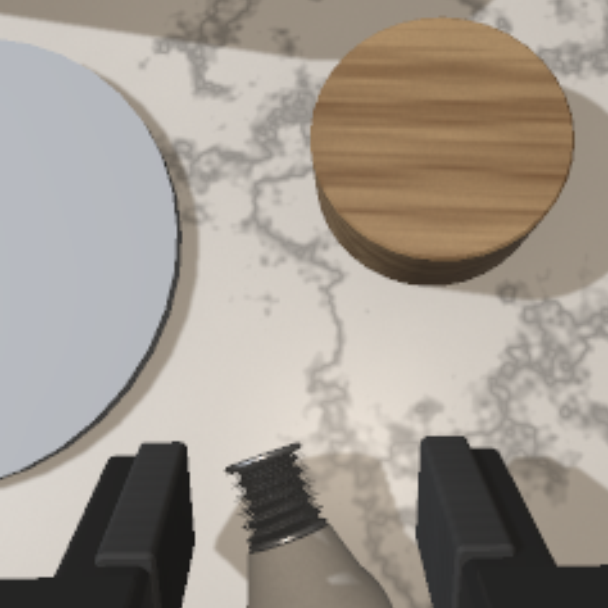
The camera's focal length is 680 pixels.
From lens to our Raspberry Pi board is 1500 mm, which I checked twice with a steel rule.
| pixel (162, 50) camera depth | 144 mm |
